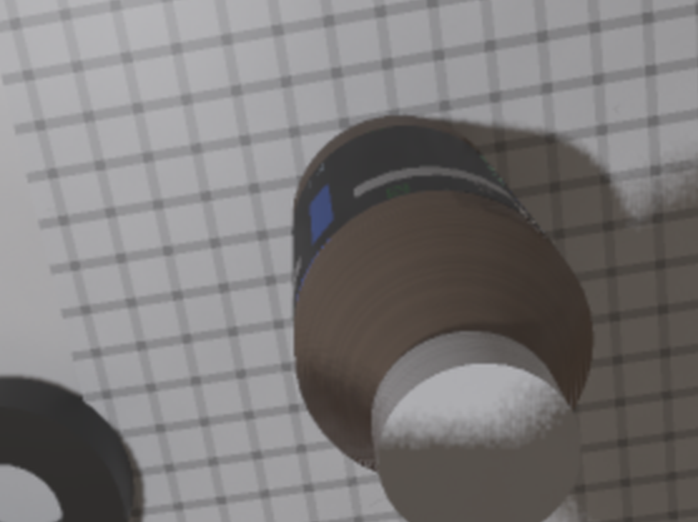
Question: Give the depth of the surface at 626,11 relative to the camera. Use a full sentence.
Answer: The surface at 626,11 has a depth from the camera of 28.1cm.

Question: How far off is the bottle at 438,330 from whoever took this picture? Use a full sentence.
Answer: Relative to the camera, the bottle at 438,330 sits at a depth of 17.7cm.

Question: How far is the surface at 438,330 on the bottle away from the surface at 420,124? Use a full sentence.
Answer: A straight line from the surface at 438,330 on the bottle to the surface at 420,124 would be 10.7cm long.

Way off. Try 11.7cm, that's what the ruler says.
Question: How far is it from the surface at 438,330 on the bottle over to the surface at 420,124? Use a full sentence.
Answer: The segment joining the surface at 438,330 on the bottle and the surface at 420,124 has a length of 11.7cm.

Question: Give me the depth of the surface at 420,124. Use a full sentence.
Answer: The surface at 420,124 has a depth from the camera of 30.1cm.

